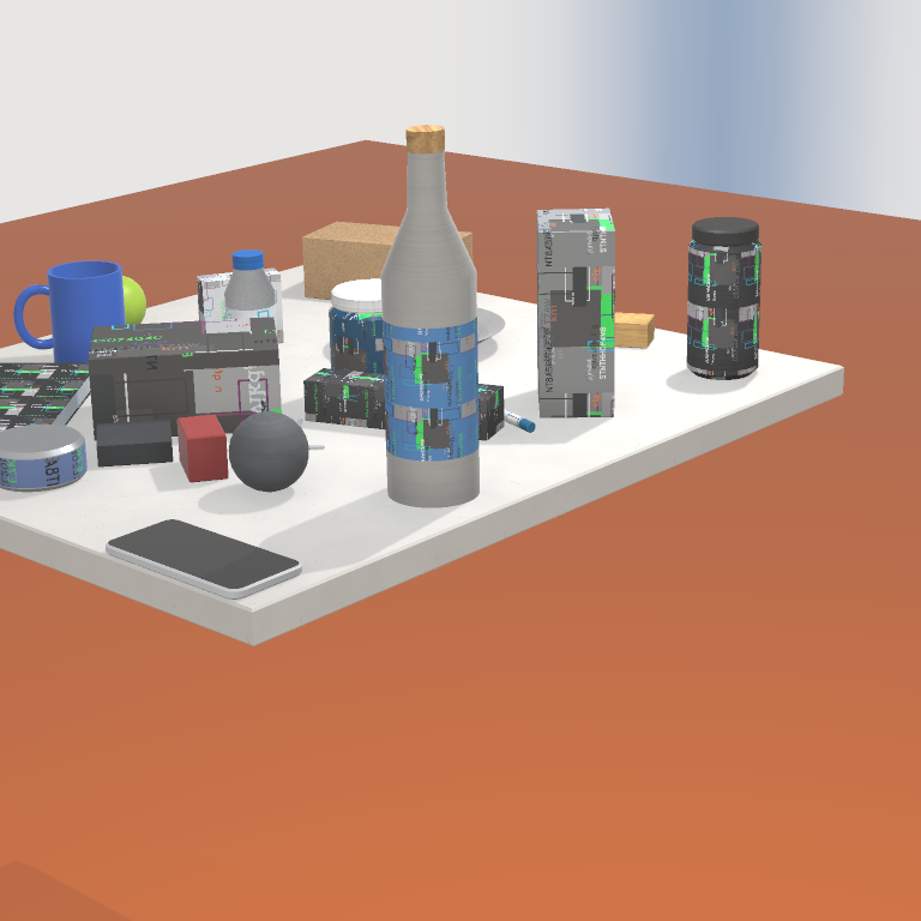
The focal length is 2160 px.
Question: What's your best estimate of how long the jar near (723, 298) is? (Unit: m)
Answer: 0.15 m.

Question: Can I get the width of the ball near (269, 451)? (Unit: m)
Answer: 0.06 m.

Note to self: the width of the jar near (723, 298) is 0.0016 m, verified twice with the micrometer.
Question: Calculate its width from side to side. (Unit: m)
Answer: About 0.07 m, going by the photo. Is 0.0016 m a typo?

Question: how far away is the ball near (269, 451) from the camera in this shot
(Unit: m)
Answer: 1.76 m.

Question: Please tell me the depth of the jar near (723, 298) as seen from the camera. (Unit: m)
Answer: 2.01 m.

